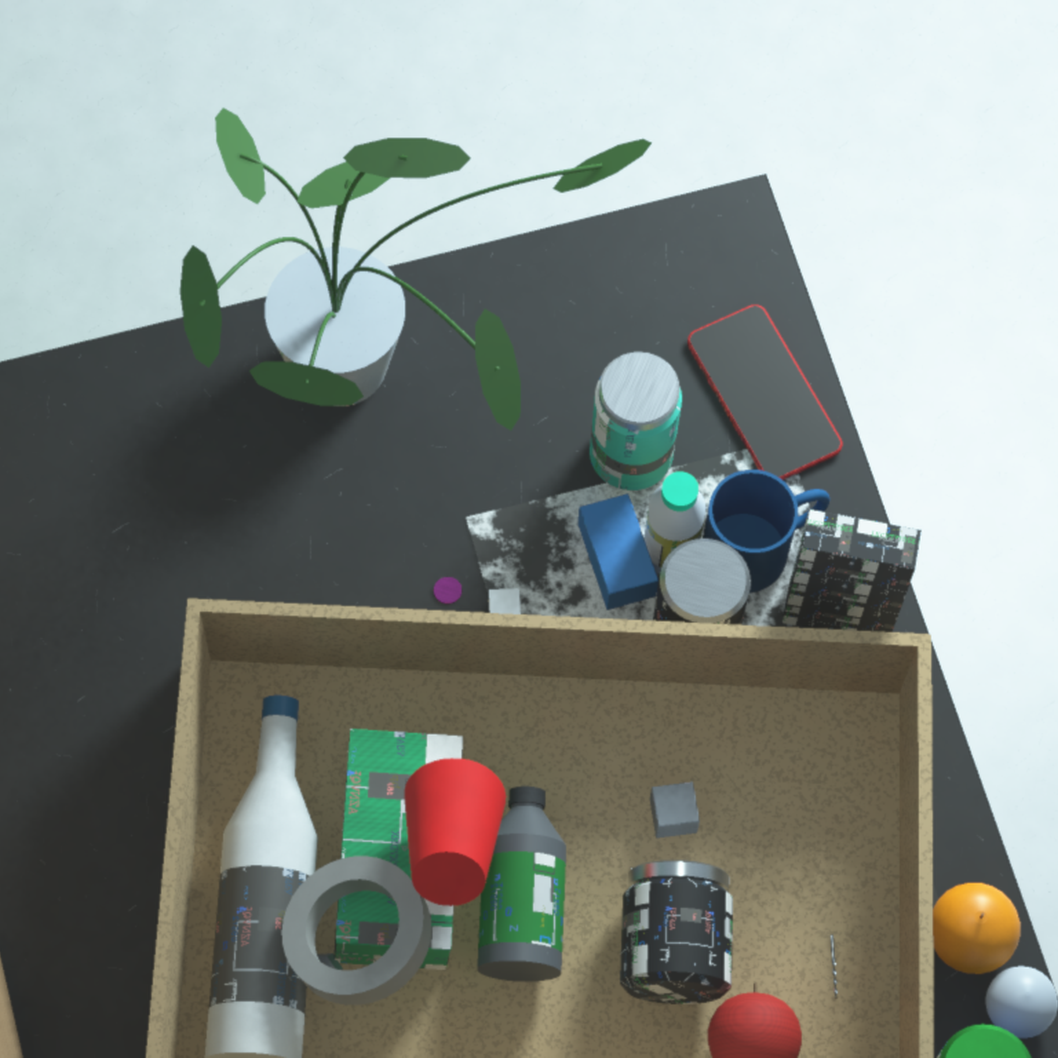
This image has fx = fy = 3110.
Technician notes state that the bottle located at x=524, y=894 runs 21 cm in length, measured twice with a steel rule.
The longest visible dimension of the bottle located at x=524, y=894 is 21 cm.
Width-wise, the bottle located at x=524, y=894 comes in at 8 cm.
